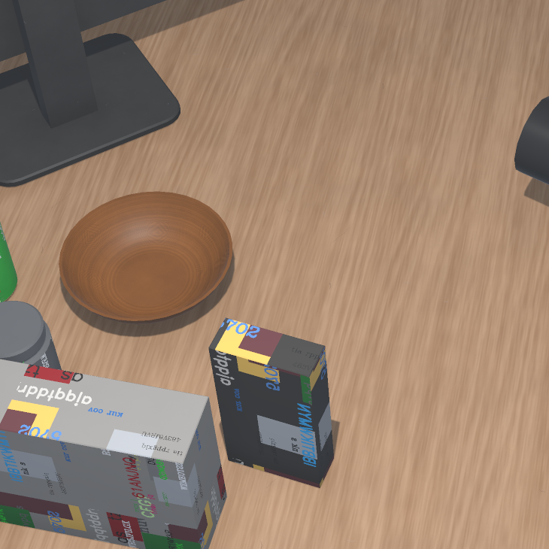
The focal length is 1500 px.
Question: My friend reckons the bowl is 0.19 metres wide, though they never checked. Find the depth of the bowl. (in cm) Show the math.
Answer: Actual size ≈ 16.8 cm
Endpoints: (59, 257), (231, 257)
Size in the image = 231 - 59 = 172 px
Distance = focal length × actual size / size in the image = 1500 × 16.8 / 172 = 146.5 cm
